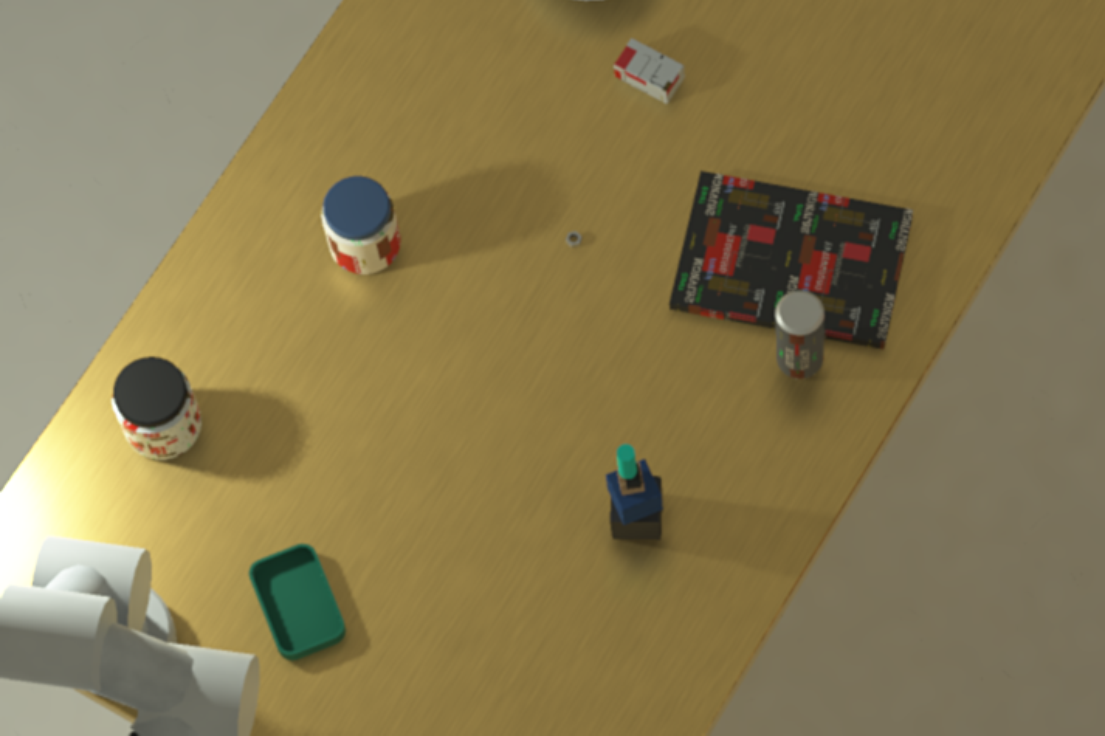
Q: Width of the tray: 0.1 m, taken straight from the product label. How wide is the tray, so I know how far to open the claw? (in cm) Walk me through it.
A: Physical size ~ 10.0 cm (given)
Answer: 10.0 cm
